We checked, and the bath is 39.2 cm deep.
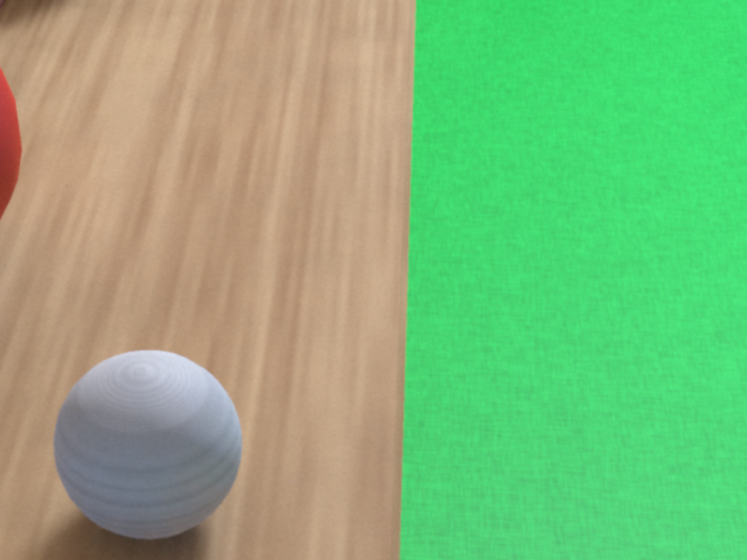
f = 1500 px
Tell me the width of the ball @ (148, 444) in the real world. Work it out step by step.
Depth ≈ 30.9 cm
Opposite edges: (53, 444), (242, 444)
Size in the image = 242 − 53 = 189 px
Physical size = depth × size in the image ÷ focal length = 30.9 × 189 ÷ 1500 = 3.9 cm
